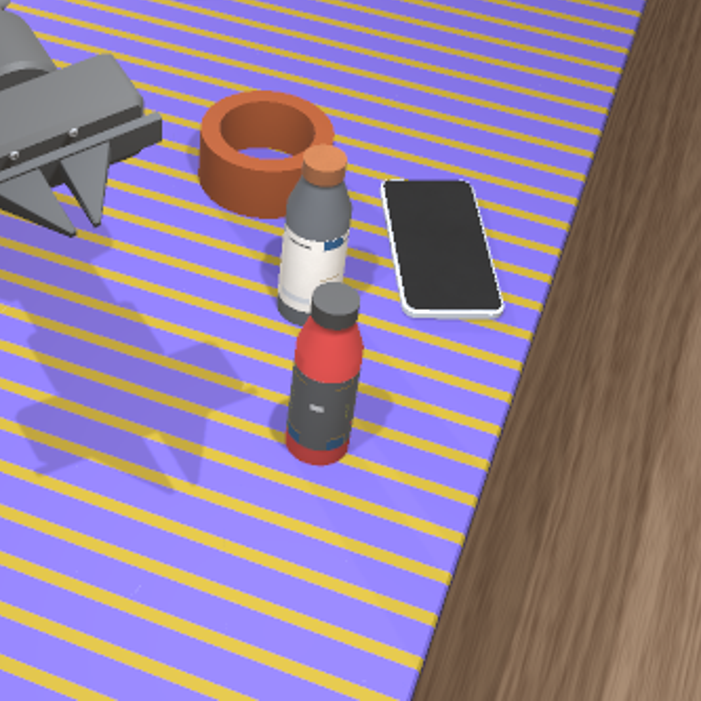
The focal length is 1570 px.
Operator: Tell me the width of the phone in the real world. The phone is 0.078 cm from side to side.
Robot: Roughly 0.078 meters. The 0.078 cm figure must have the wrong number or unit.
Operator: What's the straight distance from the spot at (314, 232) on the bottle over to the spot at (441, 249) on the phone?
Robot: About 0.159 meters apart.
